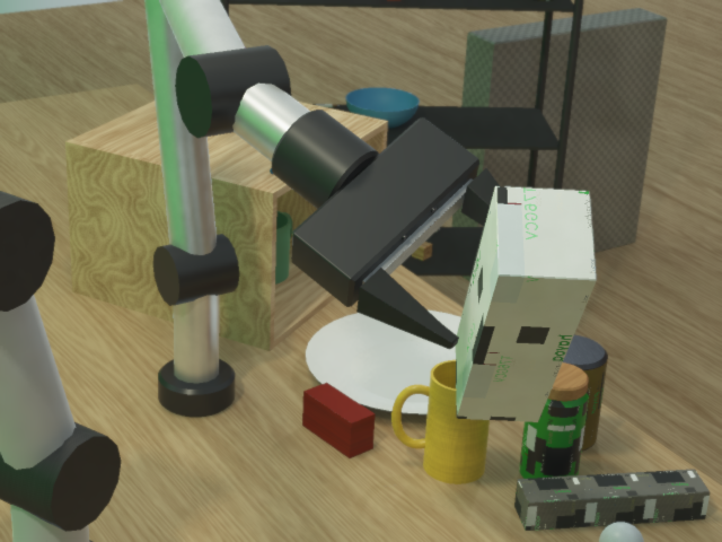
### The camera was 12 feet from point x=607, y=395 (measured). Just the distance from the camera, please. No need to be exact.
12 feet.

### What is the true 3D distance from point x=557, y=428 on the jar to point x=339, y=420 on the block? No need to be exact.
About 1 foot.

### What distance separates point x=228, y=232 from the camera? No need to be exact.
About 6 feet.

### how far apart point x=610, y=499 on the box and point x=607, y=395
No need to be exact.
About 7 feet.

